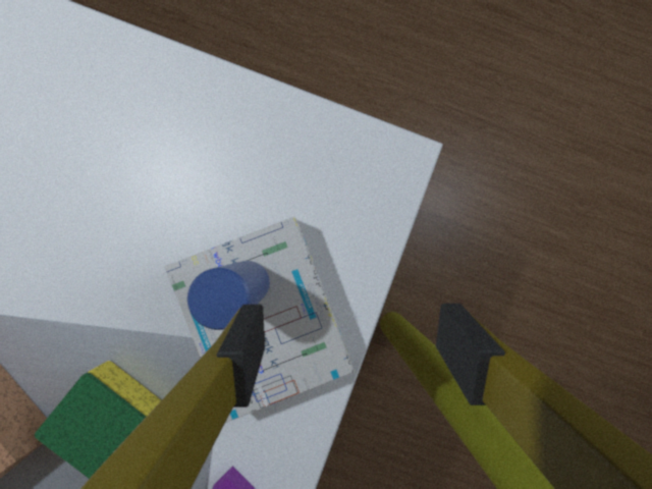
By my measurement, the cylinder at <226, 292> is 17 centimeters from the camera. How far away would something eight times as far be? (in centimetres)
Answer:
136 centimeters.
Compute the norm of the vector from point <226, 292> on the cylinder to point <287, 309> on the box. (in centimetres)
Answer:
About 8.1 centimeters.
